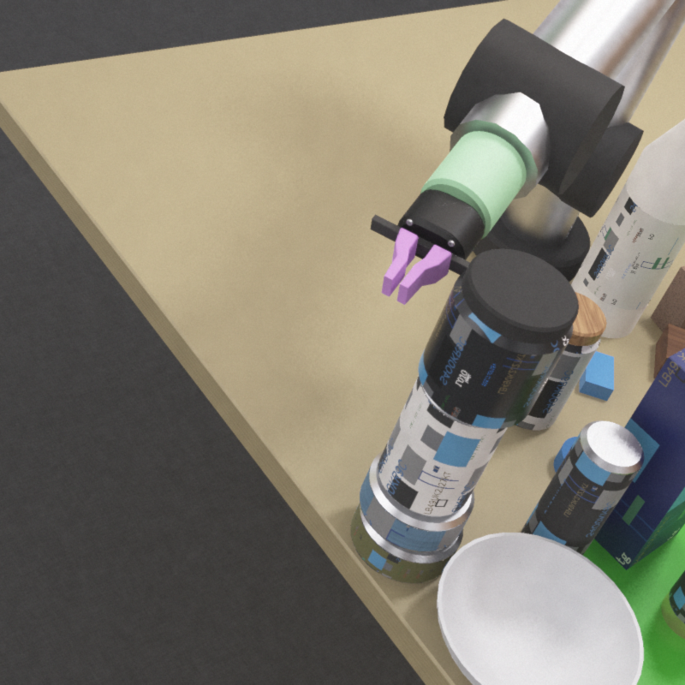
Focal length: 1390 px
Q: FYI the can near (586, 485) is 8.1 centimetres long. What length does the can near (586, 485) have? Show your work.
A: Physical span ≈ 8.1 cm (from the question)
So the length is 8.1 cm.
